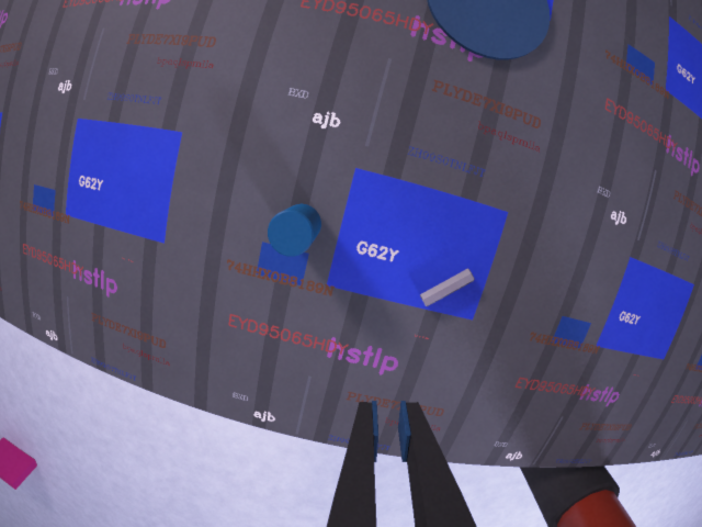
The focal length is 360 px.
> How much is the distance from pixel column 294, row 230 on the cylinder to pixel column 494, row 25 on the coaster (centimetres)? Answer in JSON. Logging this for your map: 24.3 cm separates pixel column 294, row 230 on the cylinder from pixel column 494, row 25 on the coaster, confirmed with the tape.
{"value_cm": 24.3}
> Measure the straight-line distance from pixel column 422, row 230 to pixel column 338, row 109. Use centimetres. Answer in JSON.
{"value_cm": 12.3}
